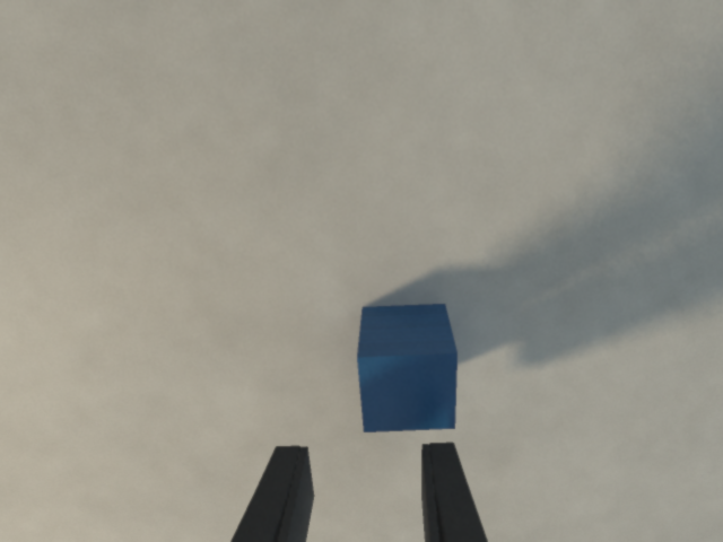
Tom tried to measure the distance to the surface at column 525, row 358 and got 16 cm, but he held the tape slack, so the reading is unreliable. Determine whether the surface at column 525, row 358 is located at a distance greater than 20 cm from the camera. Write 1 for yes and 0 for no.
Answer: 0
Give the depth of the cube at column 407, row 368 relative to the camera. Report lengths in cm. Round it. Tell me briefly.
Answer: About 14 cm from the camera.
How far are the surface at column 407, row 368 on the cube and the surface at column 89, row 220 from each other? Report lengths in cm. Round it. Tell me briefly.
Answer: Roughly 12 cm in a straight line.
